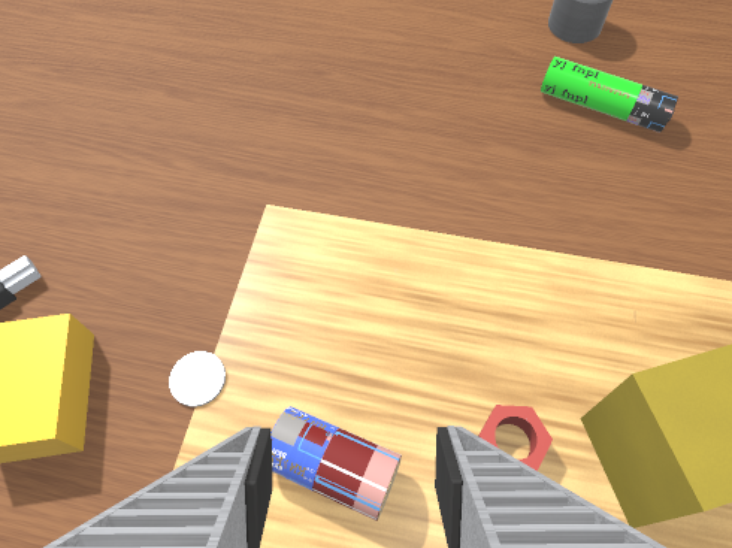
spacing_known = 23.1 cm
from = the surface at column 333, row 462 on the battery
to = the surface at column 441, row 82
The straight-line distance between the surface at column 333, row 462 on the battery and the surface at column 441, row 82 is 23.1 cm.
